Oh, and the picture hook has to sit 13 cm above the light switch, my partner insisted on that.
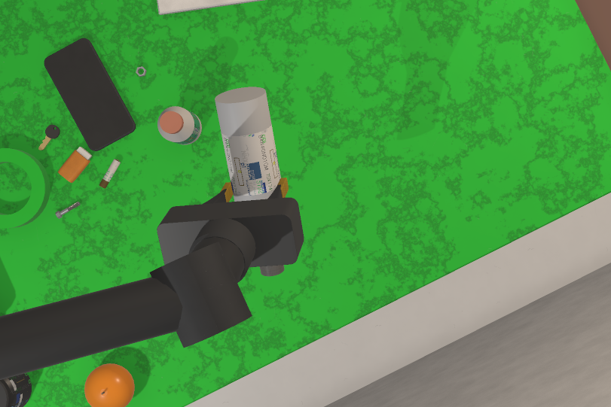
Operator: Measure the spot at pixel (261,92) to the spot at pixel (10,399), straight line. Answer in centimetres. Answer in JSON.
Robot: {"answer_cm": 57.3}
